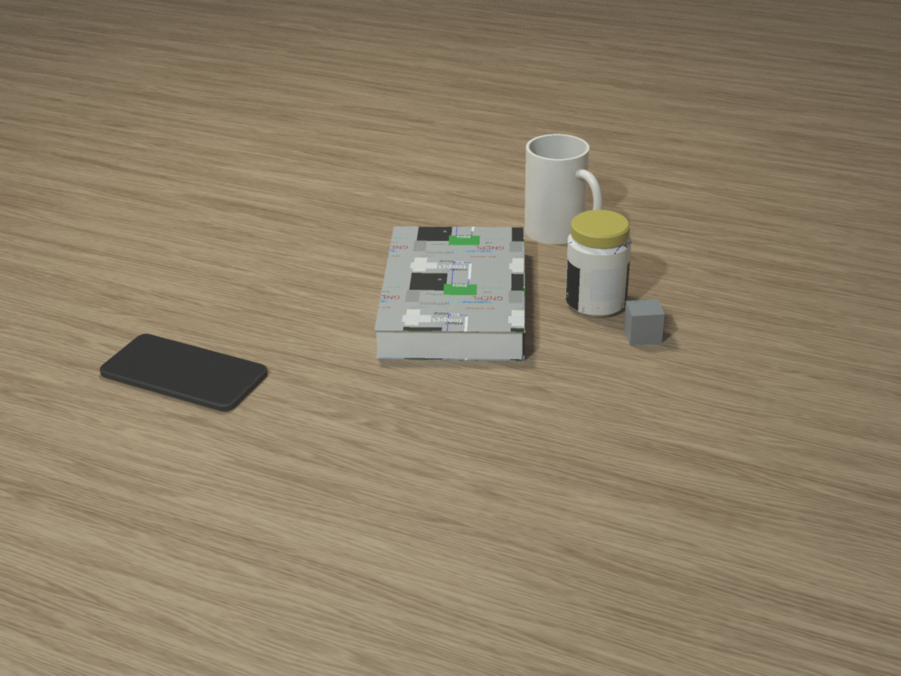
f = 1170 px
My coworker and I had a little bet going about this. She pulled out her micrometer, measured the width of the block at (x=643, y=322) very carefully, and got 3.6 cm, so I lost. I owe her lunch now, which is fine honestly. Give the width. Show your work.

True size ~ 3.6 cm (given)
Answer: 3.6 cm
